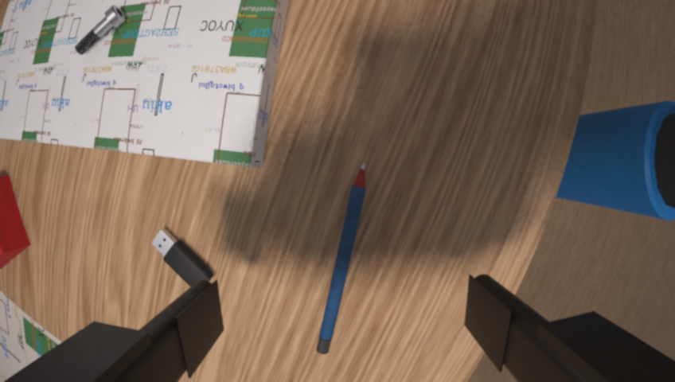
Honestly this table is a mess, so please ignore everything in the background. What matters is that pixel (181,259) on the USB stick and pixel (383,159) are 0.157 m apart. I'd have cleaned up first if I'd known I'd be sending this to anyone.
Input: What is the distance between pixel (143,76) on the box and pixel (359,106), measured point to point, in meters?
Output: 0.147
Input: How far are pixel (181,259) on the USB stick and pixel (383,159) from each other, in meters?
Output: 0.157
